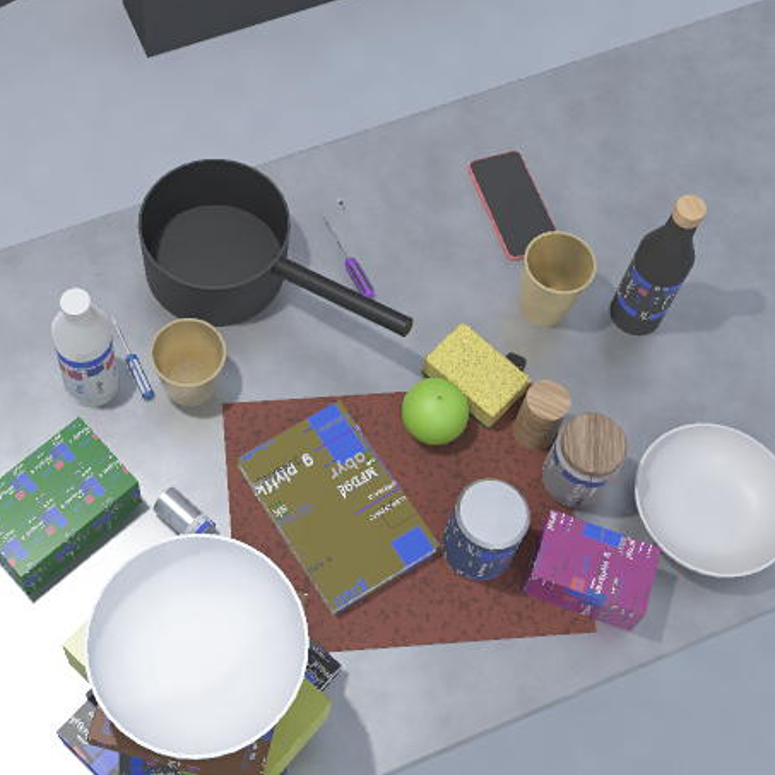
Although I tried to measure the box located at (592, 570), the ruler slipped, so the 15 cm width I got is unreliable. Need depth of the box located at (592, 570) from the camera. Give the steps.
Actual span ≈ 12.0 cm
Endpoints: (534, 550), (650, 591)
Apparent span = √((650 - 534)² + (591 - 550)²) = 123 px
Focal length ≈ 1430 px
Depth = focal length · actual span / apparent span = 1430 · 12.0 / 123 = 139.5 cm
